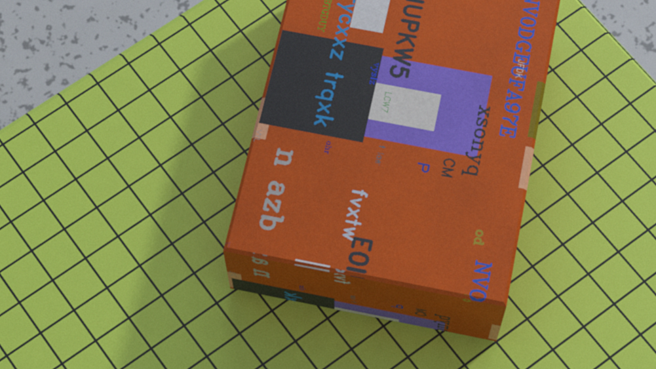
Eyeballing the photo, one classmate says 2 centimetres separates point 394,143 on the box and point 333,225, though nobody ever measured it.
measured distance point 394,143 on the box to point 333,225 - 2.6 centimetres.
